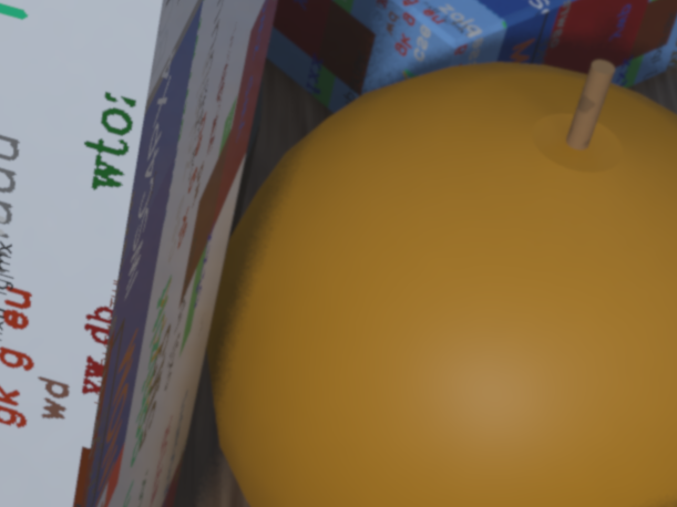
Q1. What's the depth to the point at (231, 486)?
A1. Roughly 263 millimetres.

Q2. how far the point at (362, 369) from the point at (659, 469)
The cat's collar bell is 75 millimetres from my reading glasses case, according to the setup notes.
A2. Around 32 millimetres, point to point.

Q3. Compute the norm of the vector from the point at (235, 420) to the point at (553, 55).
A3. About 115 millimetres, straight-line.

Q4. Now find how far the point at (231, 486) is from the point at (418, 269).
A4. I get 62 millimetres.

